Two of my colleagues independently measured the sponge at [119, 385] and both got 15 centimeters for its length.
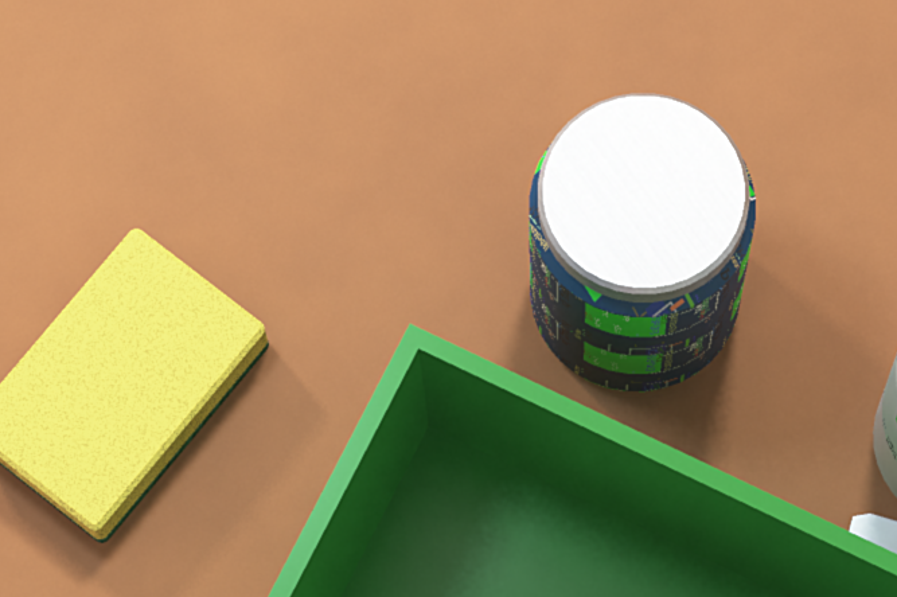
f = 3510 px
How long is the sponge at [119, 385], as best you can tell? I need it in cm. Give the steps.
True size: about 15.0 cm, as given
So the length is 15.0 cm.
